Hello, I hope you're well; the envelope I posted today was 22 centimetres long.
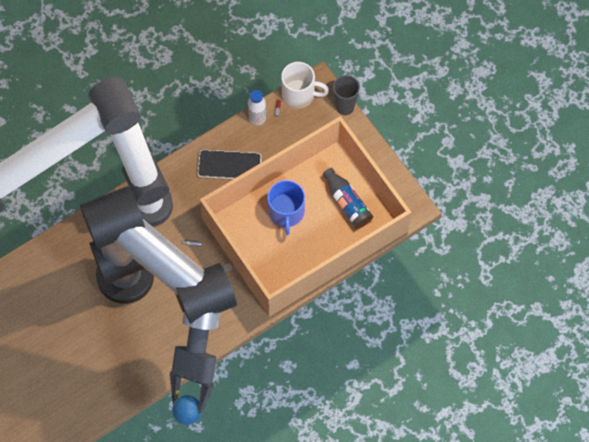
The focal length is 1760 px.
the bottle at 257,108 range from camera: 428 centimetres.
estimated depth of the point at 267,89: 526 centimetres.
